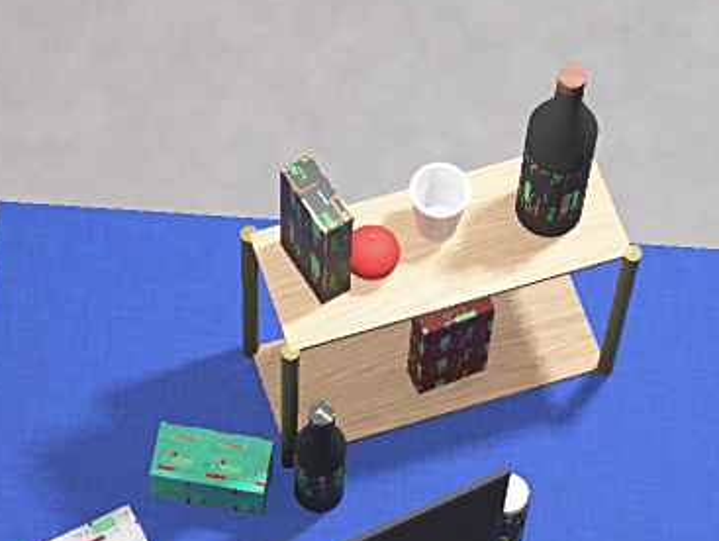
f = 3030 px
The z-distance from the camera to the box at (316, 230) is 3.24 m.
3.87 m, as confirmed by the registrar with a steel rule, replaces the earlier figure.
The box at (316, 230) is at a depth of 3.87 m.
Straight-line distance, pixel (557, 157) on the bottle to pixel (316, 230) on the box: 0.32 m.
